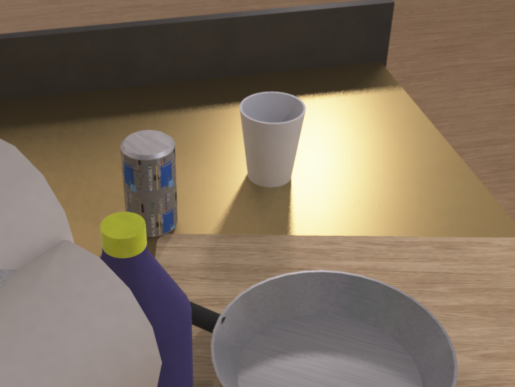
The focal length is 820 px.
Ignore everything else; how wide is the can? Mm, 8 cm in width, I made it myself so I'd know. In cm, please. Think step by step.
Physical span = 8.0 cm (as stated)
No estimate is needed, so the answer is 8.0 cm.
